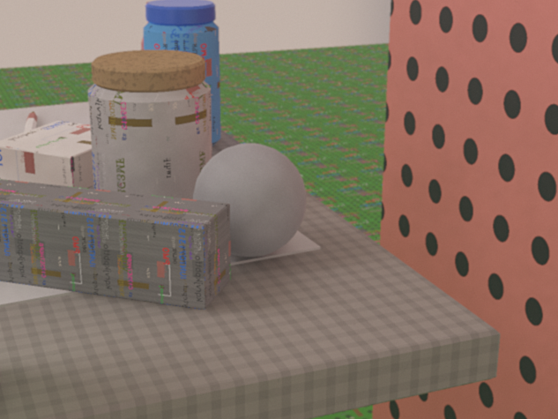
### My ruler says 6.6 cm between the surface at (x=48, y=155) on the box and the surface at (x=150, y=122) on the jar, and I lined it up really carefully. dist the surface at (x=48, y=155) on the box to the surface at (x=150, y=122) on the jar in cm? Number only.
6.6

